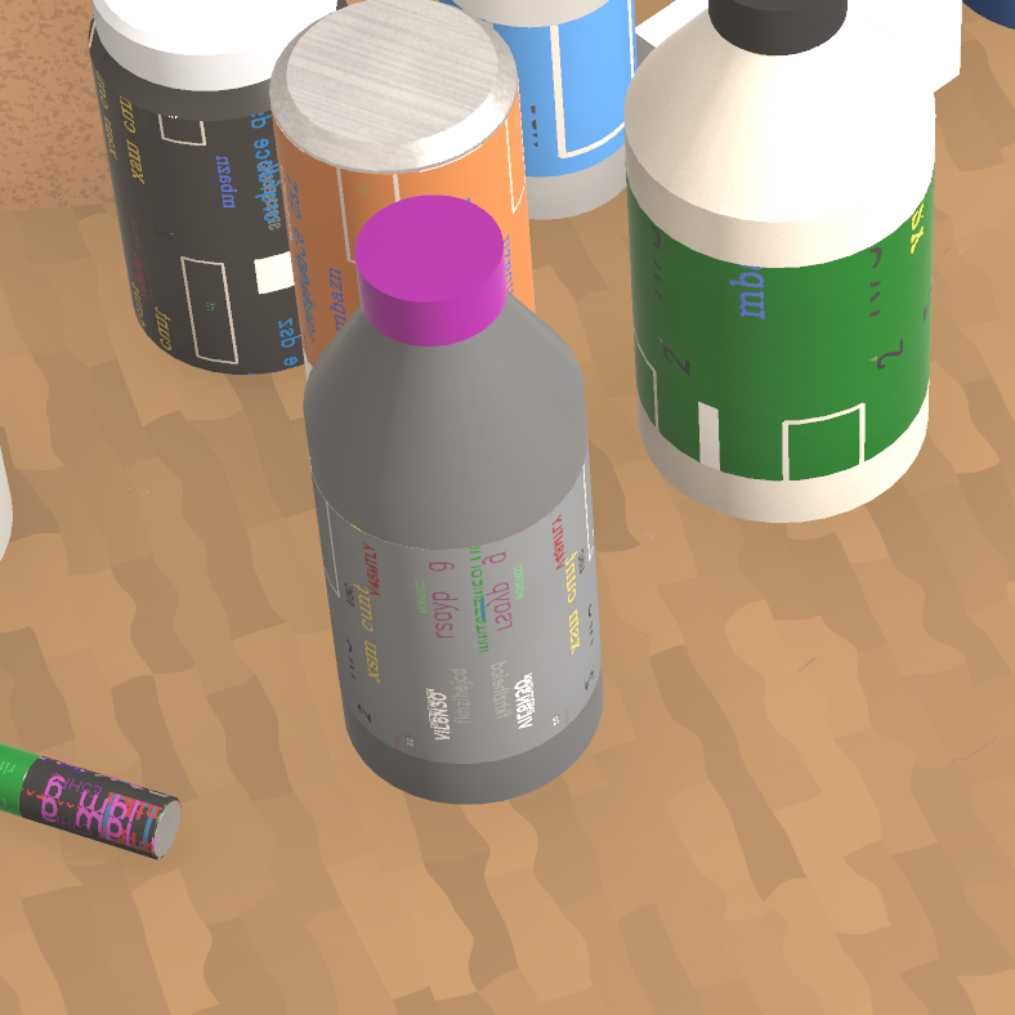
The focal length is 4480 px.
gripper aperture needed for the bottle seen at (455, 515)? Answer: 5.7 cm.
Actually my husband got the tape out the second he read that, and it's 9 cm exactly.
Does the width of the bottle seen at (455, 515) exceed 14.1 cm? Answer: Nope.
